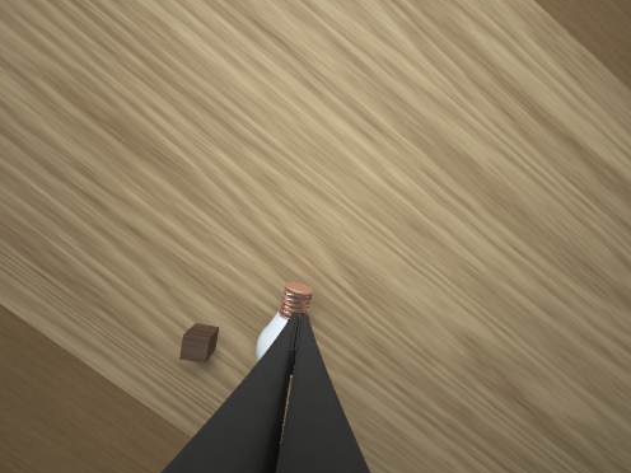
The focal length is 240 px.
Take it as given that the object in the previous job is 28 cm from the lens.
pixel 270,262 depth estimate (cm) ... 23
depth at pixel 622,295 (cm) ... 24
